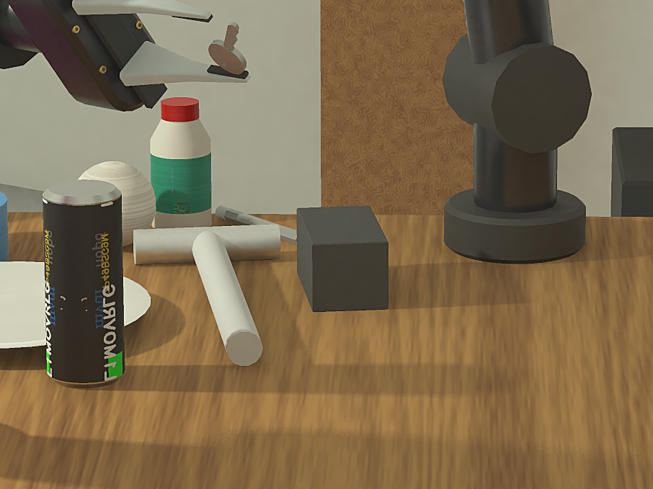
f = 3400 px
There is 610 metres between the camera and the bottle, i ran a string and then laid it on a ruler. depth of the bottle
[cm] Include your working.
610 metres can't be right, so I'll go by the picture.
Real span ~ 10.2 cm
Edges: (179, 97), (181, 227)
Apparent span = sqrt((181 - 179)**2 + (227 - 97)**2) = 130 px
Distance = focal length * real span / apparent span = 3400 * 10.2 / 130 = 266.8 cm
